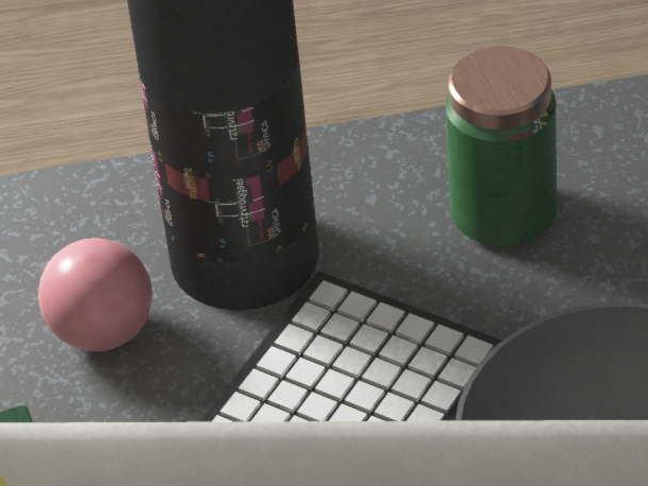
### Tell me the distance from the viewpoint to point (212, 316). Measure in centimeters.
150

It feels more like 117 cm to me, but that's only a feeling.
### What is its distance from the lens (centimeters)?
150

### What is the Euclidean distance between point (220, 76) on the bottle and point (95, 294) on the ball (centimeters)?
15

